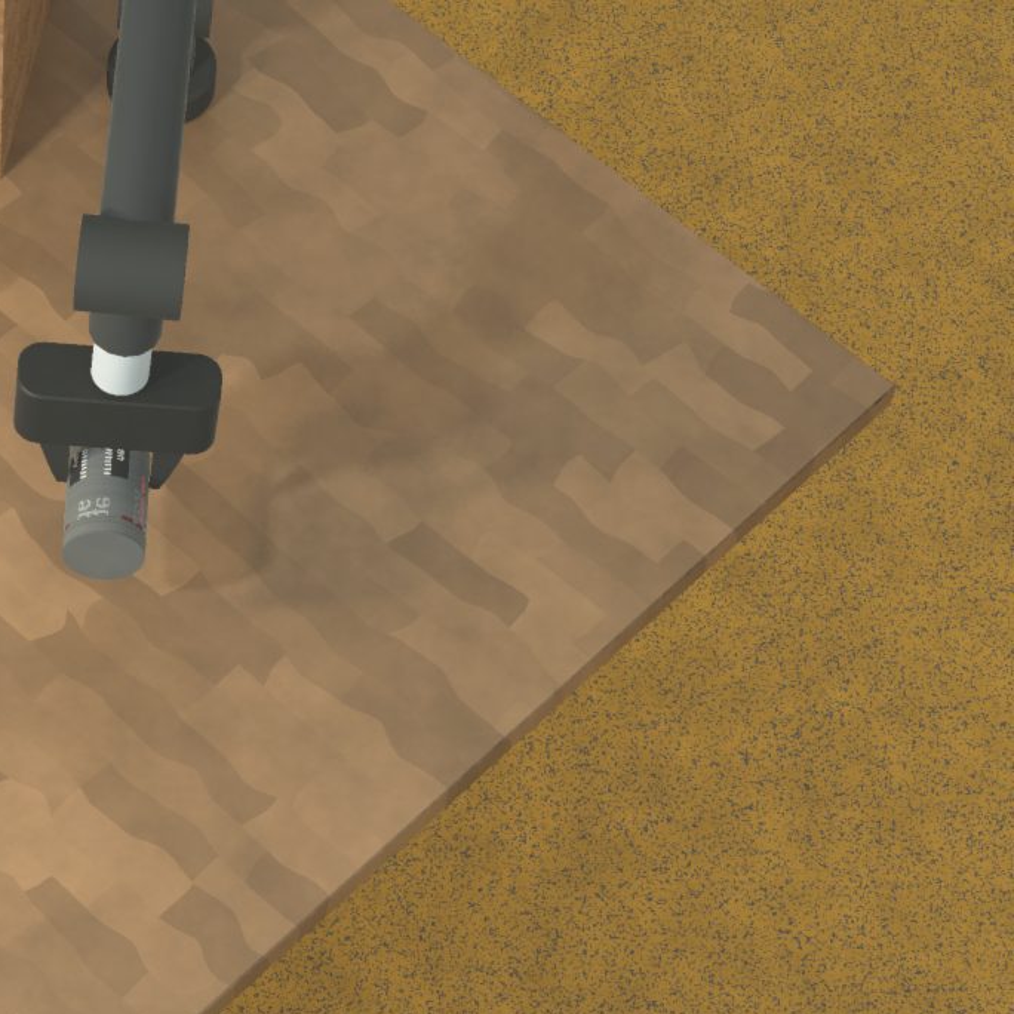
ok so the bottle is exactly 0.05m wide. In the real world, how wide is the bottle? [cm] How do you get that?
Physical size = 5.0 cm (your figure)
Answer: 5.0 cm
